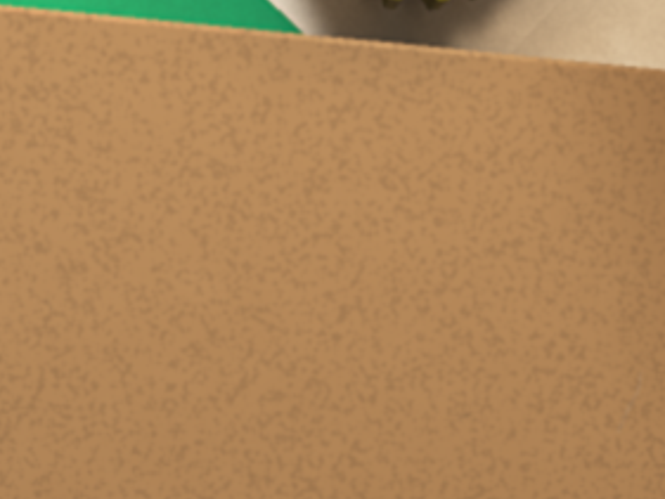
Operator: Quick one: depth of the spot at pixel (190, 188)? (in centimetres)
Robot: 15.8 centimeters
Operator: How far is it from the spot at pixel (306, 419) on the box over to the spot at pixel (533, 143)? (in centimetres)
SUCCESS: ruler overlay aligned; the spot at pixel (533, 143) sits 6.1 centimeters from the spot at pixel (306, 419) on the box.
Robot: 6.1 centimeters
